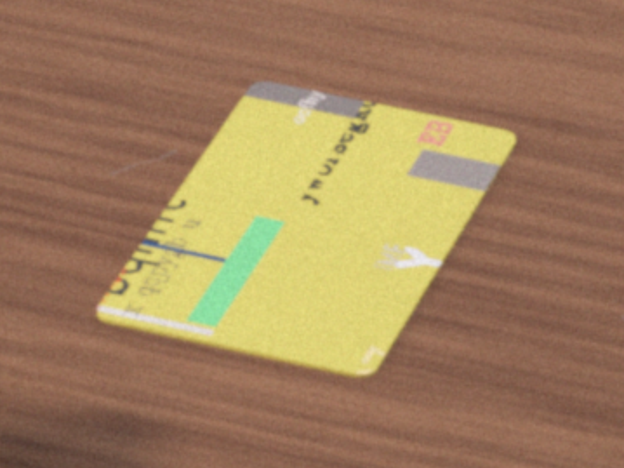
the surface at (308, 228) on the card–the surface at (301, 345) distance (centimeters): 3.8
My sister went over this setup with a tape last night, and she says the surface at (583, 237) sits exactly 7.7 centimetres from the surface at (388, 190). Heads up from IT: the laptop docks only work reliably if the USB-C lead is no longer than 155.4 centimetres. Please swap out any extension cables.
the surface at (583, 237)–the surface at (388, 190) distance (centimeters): 7.7
